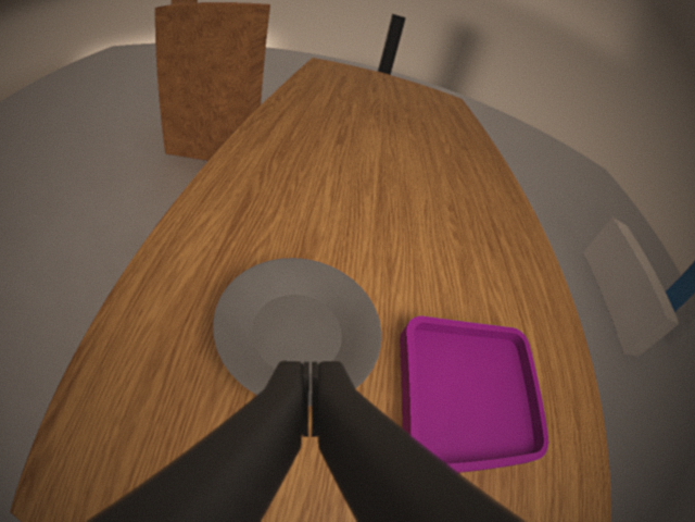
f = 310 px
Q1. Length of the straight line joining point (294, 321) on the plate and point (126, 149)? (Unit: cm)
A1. About 180 centimetres.

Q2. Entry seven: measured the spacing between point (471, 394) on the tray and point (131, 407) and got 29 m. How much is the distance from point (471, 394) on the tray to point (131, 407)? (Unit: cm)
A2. I think there's been a mix-up: it looks like 29 centimetres, not 29 m.

